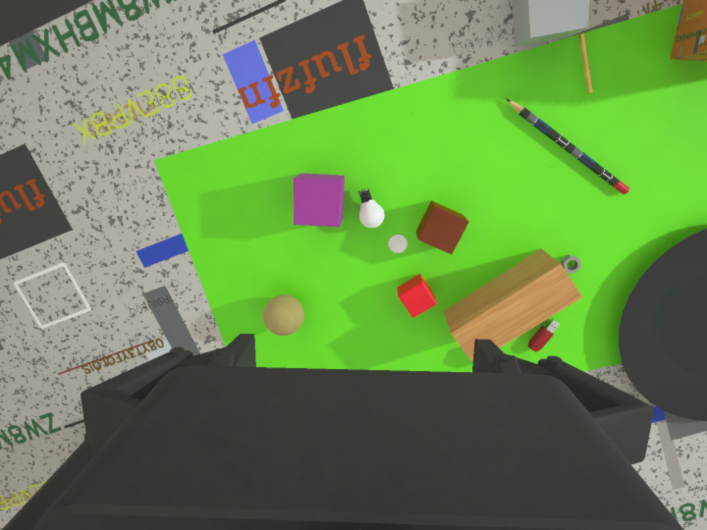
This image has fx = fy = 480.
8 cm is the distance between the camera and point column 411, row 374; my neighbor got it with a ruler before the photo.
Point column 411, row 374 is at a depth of 8 cm.
